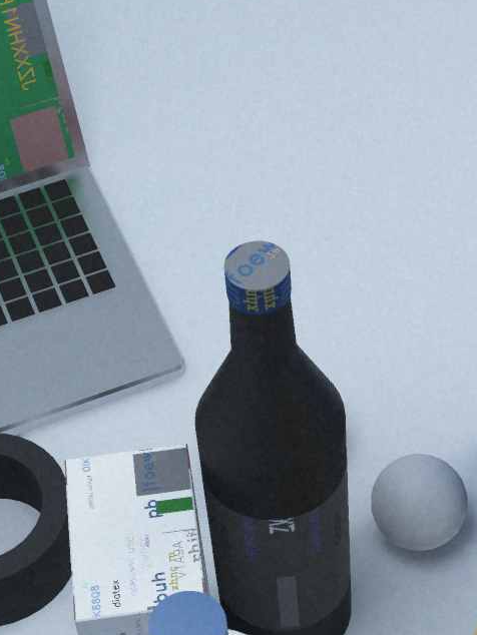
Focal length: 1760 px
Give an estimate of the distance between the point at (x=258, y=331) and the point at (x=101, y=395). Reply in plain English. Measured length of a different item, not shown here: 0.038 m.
Roughly 0.331 m.
